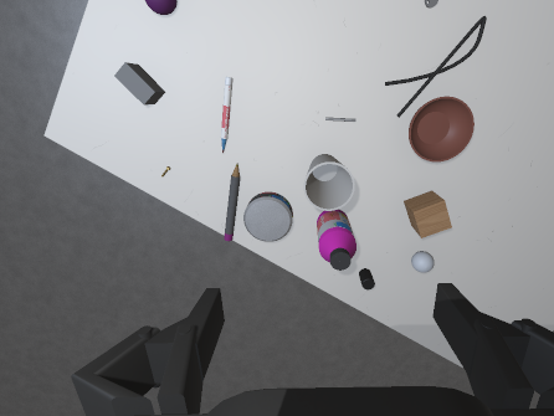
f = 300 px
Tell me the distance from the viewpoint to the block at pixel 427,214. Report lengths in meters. 0.475
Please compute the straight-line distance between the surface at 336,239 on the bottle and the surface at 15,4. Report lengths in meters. 1.545
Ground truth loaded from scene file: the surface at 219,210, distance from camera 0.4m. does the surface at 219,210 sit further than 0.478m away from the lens nope
